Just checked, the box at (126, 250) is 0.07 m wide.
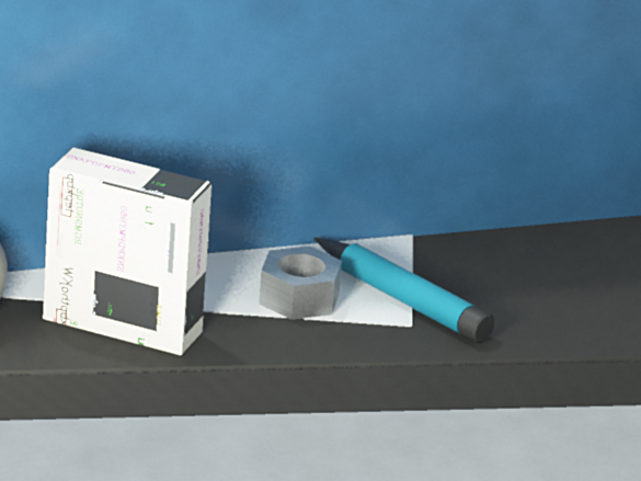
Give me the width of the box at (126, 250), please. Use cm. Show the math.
True span = 7.0 cm (your figure)
Answer: 7.0 cm
